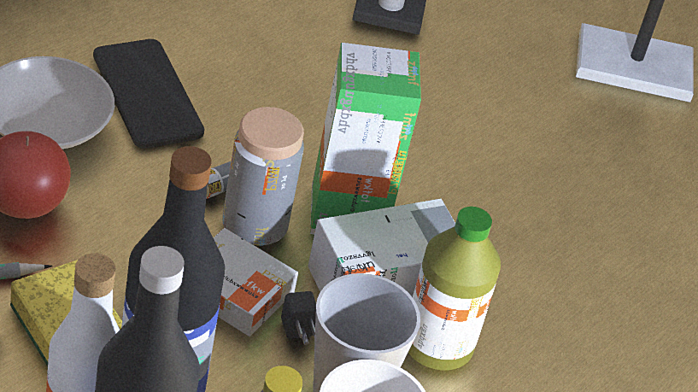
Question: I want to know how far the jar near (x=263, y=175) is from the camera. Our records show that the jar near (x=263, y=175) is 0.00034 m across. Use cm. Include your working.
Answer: 0.00034 m can't be right, so I'll go by the picture.
Actual size ≈ 6.2 cm
Endpoints: (230, 169), (296, 182)
Size in pixels = √((296 − 230)² + (182 − 169)²) = 67 px
Focal length ≈ 1740 px
Depth = focal length × actual size ÷ size in pixels = 1740 × 6.2 ÷ 67 = 161.0 cm
